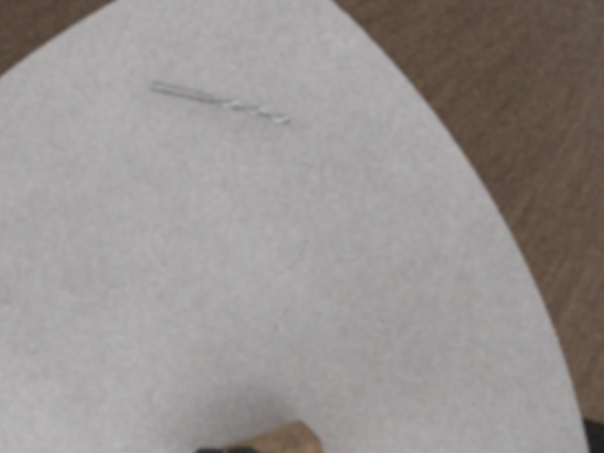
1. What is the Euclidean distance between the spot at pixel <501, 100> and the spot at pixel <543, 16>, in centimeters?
89 cm
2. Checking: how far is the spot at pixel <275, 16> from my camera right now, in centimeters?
18 cm
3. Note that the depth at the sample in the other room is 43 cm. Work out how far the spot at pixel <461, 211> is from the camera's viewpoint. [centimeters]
19.4 cm
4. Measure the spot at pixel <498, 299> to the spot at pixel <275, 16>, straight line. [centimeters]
18.8 cm
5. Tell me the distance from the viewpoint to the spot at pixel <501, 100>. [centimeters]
125.6 cm
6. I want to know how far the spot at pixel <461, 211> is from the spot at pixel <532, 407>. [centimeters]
13.2 cm
